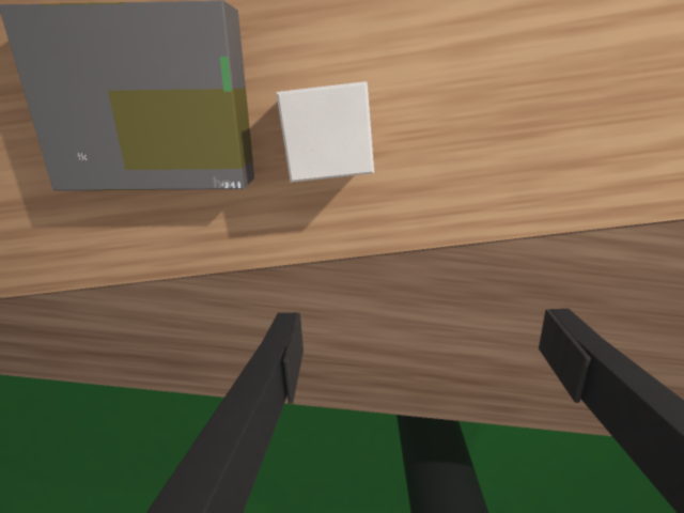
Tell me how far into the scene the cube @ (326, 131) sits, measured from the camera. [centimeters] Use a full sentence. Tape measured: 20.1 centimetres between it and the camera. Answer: The cube @ (326, 131) has a depth from the camera of 20.1 cm.
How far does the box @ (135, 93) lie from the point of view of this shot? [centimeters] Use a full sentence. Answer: Seen from the camera, the box @ (135, 93) lies at a depth of 20.8 cm.
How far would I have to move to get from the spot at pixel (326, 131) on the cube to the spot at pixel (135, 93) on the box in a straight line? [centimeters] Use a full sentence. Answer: The distance from the spot at pixel (326, 131) on the cube to the spot at pixel (135, 93) on the box is 10.1 cm.
